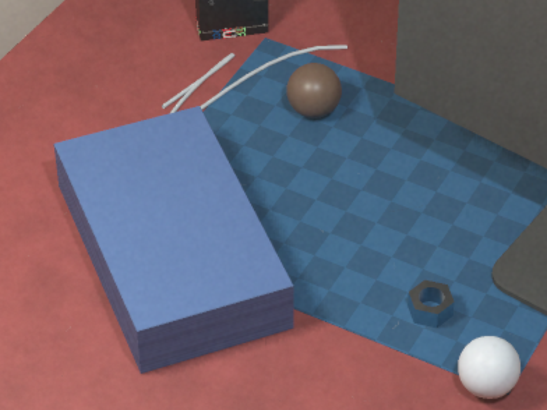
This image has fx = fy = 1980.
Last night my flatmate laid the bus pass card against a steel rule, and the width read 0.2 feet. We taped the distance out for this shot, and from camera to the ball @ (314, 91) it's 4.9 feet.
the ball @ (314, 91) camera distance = 4.9 feet.
